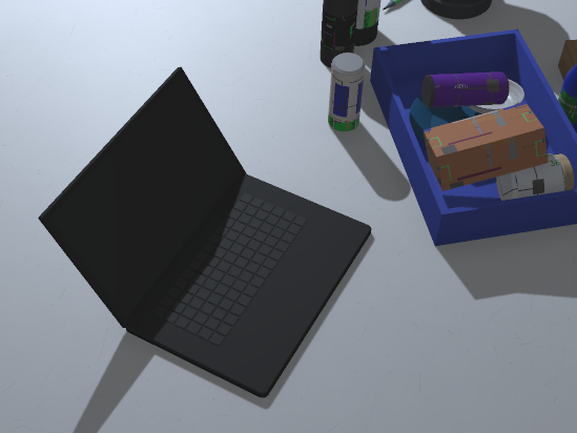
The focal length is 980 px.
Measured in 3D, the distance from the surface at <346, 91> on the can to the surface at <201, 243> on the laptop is 1 foot.
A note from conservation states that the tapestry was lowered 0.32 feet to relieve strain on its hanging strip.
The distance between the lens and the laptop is 5 feet.
